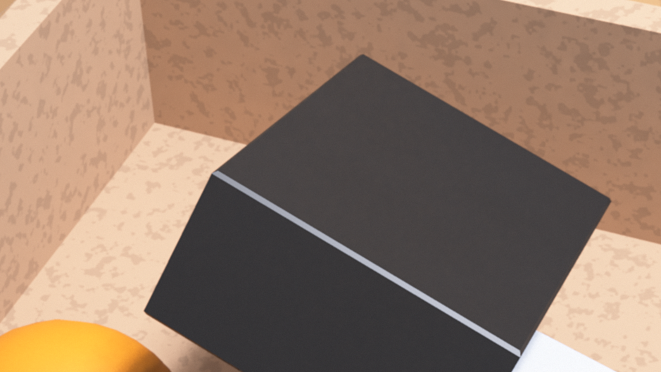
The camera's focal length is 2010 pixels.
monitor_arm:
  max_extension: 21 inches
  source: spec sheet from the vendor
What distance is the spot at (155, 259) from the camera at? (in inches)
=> About 22 inches.
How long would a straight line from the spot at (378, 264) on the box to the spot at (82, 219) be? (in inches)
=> That's roughly 8 inches.
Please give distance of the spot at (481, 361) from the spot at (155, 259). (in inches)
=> Just about 7 inches.
